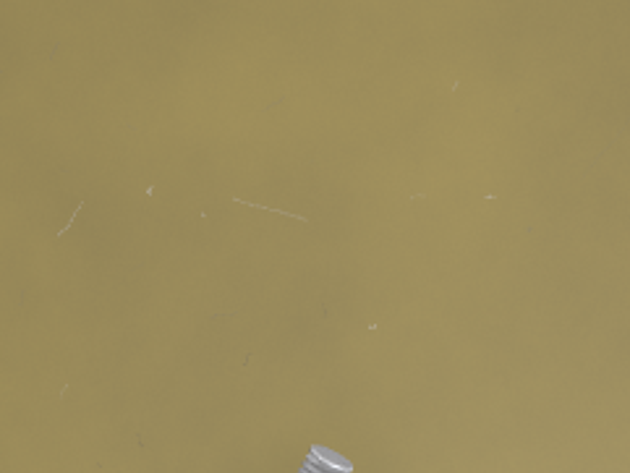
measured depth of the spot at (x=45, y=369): 0.256 m.
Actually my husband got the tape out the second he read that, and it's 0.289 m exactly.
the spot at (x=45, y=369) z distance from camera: 0.289 m.
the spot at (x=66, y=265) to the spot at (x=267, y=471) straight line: 0.085 m.
